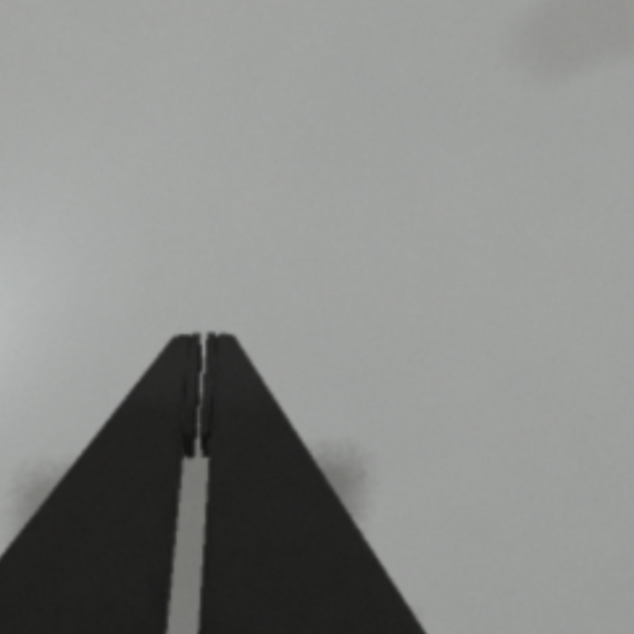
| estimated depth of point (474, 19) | 10.5 centimeters |
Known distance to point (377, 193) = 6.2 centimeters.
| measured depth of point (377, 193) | 6.2 centimeters |
